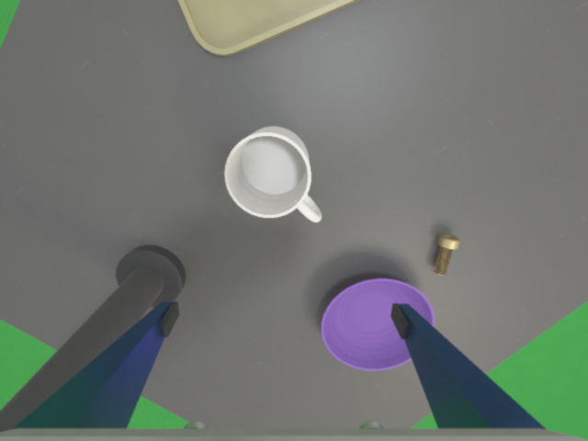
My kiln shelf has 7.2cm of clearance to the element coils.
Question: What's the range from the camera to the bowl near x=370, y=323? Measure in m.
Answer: 0.46 m

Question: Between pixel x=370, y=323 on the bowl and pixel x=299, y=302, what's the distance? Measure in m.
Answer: 0.111 m

